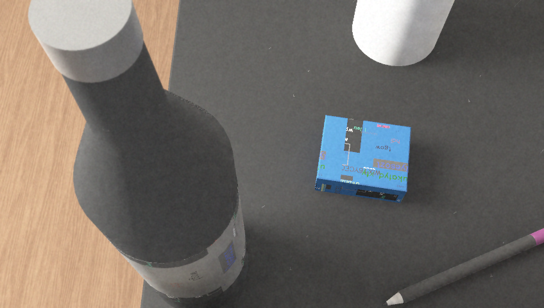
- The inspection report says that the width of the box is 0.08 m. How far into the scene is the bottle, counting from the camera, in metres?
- 0.26 m
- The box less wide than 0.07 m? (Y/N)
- N
